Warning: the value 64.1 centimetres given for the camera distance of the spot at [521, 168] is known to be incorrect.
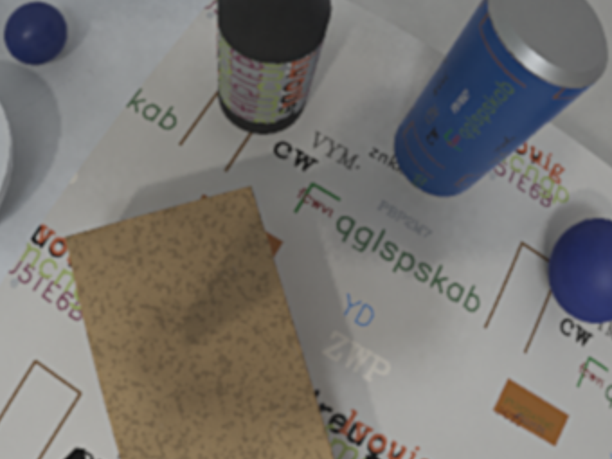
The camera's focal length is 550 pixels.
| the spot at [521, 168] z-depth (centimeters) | 31.4 |
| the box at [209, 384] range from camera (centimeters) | 20.6 |
